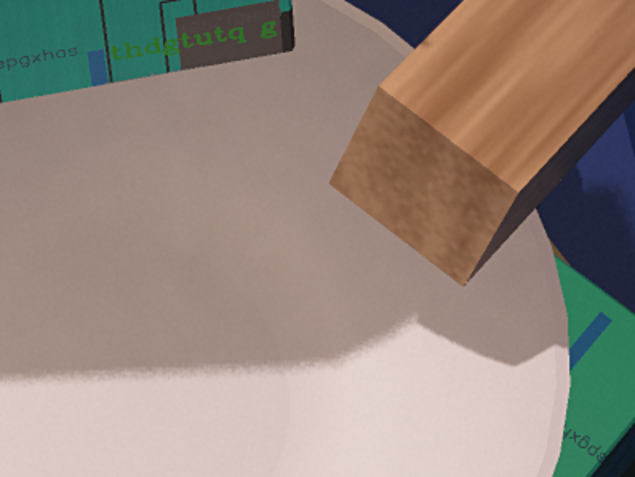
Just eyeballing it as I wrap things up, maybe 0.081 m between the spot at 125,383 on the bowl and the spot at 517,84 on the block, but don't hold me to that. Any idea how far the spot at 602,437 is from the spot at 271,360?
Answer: 0.084 m
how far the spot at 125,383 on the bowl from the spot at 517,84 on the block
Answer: 0.112 m
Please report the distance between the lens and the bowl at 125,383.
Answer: 0.782 m
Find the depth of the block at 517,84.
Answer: 0.743 m
